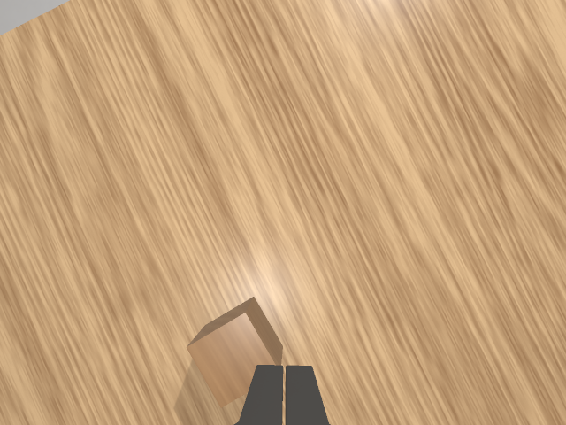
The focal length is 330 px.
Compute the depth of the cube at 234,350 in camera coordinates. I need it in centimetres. 22.7 cm
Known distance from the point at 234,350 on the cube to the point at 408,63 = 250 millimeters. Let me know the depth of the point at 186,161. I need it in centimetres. 26.3 cm
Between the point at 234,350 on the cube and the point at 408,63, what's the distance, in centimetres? 25 cm
